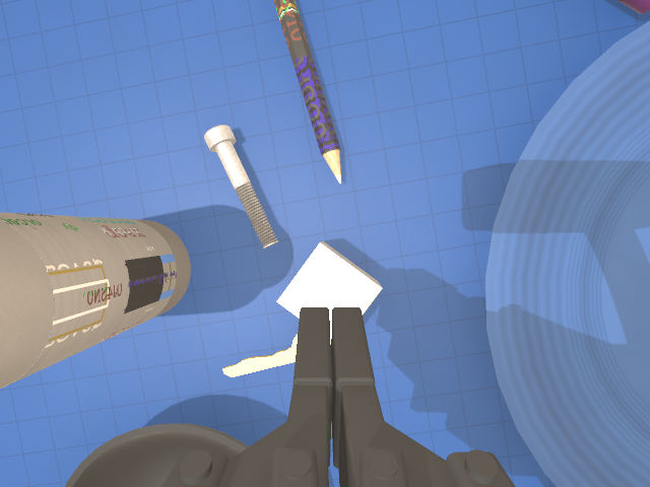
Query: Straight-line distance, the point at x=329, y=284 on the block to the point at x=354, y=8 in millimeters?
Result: 124 millimetres
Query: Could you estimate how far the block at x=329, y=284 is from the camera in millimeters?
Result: 146 millimetres
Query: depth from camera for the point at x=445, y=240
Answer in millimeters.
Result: 165 millimetres
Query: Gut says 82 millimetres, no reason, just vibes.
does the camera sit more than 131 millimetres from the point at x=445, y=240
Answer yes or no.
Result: Yes
